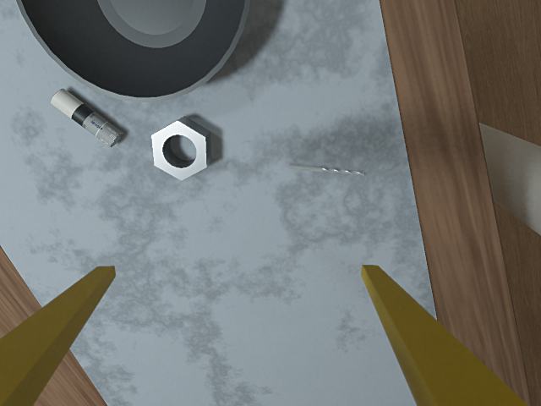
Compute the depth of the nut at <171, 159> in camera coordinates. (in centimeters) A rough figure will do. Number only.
28

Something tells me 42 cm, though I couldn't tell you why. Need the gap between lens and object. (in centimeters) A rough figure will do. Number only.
28

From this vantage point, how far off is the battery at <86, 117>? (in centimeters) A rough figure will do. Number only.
27

